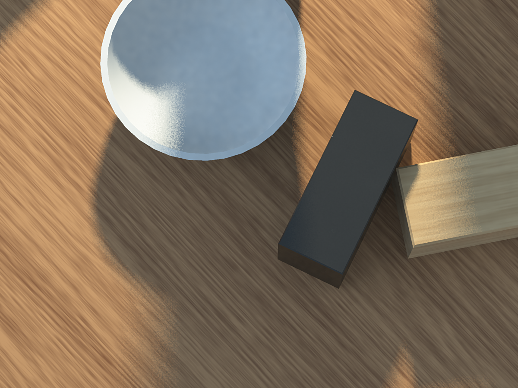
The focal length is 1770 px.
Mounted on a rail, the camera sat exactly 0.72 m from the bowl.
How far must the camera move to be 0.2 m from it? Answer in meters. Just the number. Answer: 0.52
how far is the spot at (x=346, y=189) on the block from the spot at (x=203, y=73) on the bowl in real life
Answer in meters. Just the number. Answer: 0.086
